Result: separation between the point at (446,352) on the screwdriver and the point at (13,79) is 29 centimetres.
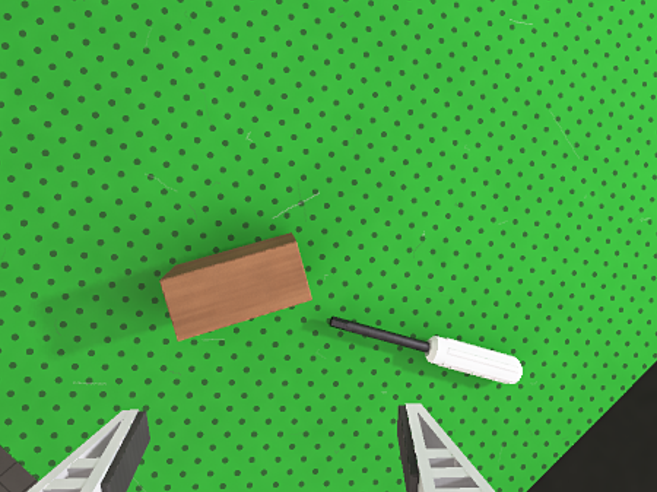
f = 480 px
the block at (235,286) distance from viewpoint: 25 centimetres
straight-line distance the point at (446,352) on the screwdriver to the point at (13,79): 29 centimetres
